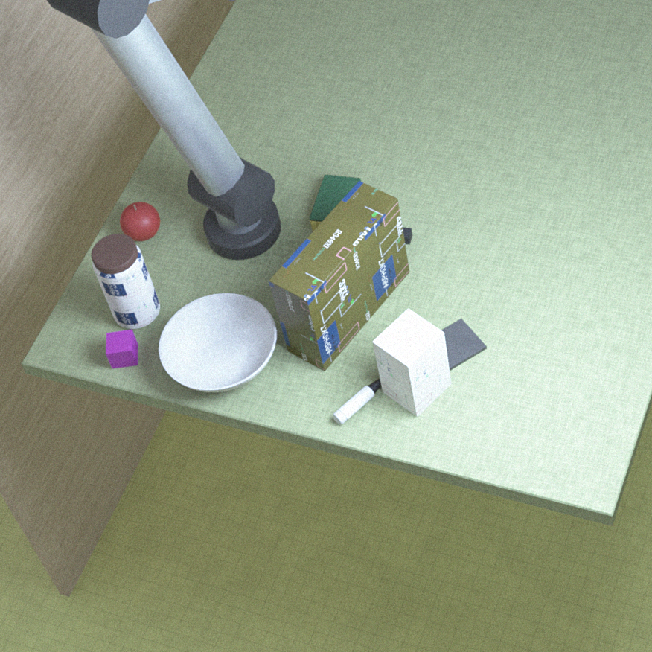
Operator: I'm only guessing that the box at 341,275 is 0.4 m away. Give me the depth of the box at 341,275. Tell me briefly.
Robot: 2.18 m.
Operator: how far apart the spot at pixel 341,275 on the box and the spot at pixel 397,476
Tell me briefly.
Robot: Just about 1.02 m.
